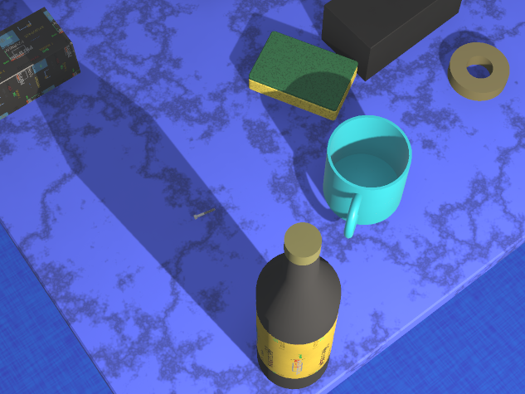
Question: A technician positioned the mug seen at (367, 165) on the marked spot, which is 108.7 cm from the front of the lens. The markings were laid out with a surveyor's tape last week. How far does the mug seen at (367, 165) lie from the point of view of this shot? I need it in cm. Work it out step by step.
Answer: Distance from the camera ≈ 108.7 cm (from the question)
There's nothing to calculate: the depth is 108.7 cm.
